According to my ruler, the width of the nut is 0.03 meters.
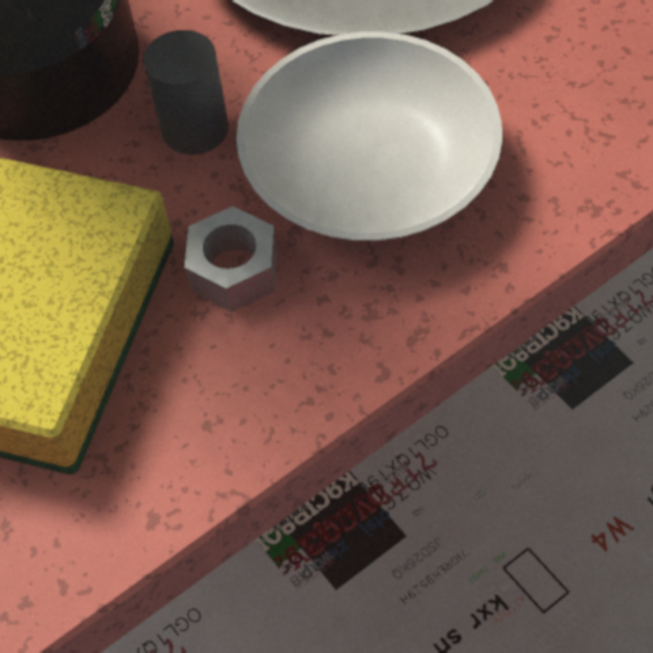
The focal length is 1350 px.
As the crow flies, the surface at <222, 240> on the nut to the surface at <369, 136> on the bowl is 0.07 meters.
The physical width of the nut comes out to 0.03 meters.
